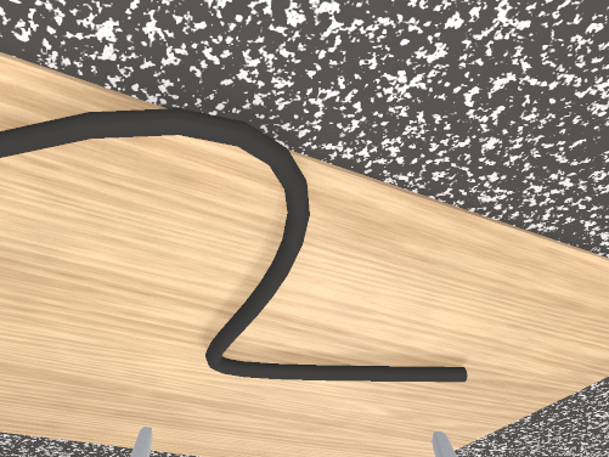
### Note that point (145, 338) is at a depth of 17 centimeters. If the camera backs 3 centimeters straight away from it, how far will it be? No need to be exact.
20 centimeters

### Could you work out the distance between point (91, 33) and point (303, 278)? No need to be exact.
8 centimeters

